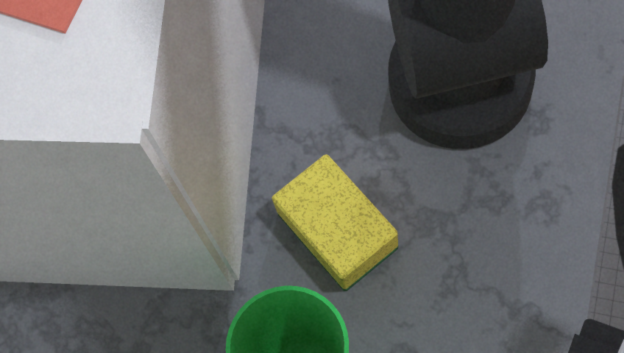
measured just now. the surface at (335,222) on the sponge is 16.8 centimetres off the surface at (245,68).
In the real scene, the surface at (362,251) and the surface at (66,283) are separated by 28.2 centimetres, point to point.
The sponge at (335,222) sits 94.9 centimetres from the camera.
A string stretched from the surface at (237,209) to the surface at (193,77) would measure 21.9 centimetres.
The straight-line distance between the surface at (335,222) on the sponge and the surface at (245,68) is 16.8 centimetres.
